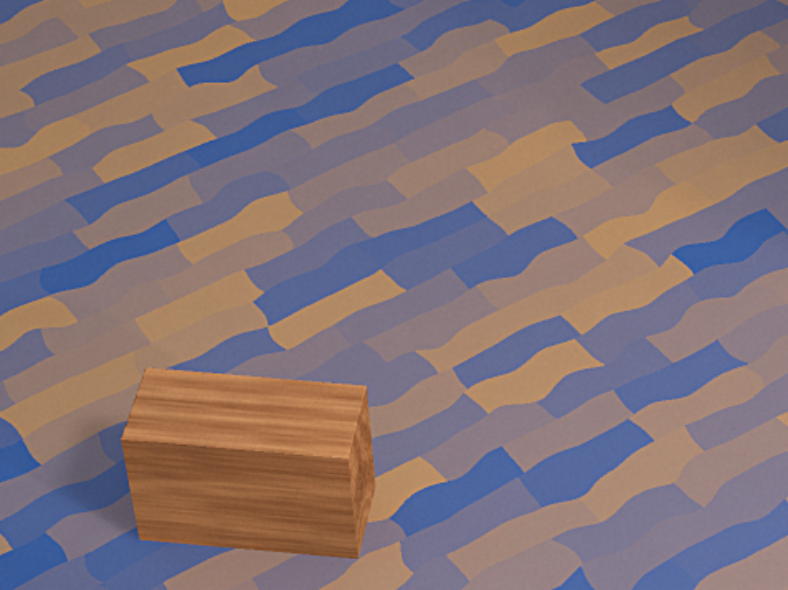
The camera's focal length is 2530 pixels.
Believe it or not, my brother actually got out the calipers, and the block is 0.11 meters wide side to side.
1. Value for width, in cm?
Measured across, the block comes to 11 cm.
